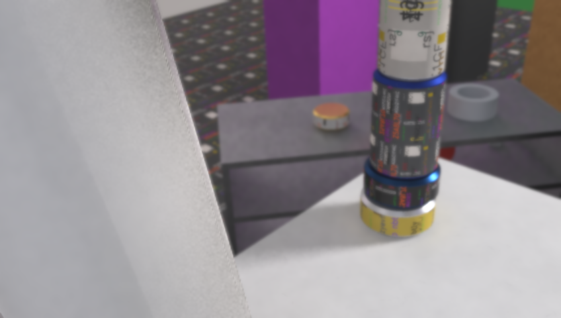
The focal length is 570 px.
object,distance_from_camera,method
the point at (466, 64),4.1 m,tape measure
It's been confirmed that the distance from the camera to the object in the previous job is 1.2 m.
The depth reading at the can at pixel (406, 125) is 0.72 m.
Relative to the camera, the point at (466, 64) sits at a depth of 4.1 m.
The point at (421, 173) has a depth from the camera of 0.75 m.
